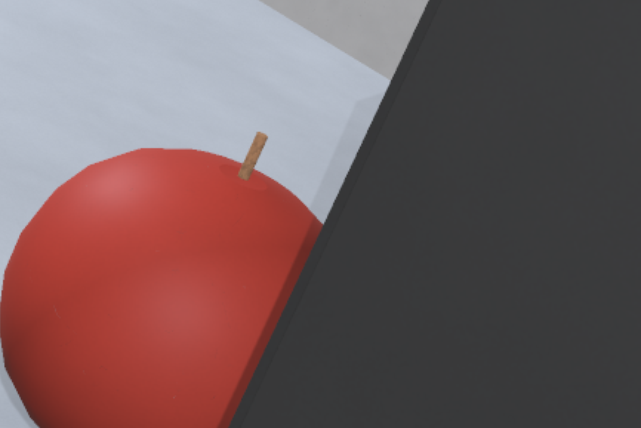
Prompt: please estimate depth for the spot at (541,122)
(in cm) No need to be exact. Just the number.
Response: 39

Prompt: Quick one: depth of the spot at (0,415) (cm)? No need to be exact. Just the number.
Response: 60

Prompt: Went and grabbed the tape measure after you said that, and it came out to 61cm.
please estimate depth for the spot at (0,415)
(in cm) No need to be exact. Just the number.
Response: 61

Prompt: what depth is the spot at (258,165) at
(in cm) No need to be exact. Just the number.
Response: 85

